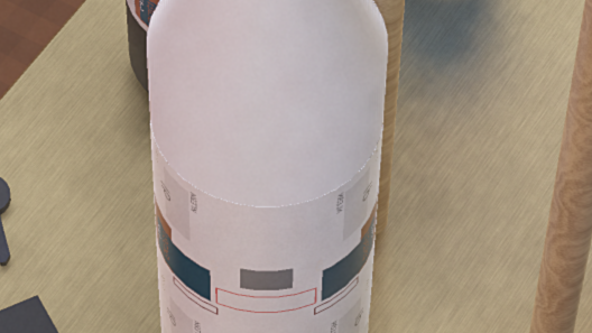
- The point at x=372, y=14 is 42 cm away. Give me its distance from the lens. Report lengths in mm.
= 420
